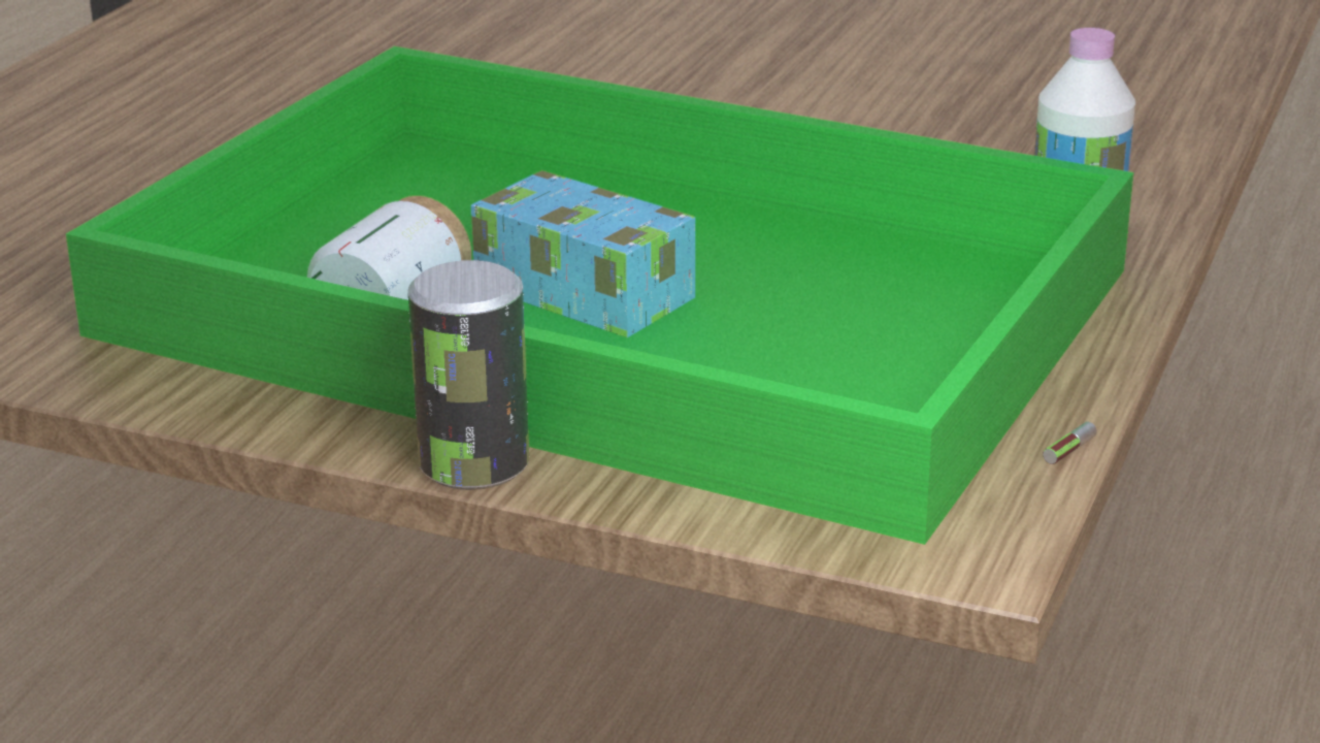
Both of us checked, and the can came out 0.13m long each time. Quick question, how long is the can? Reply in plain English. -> Along its longest axis, the can measures 0.13m.
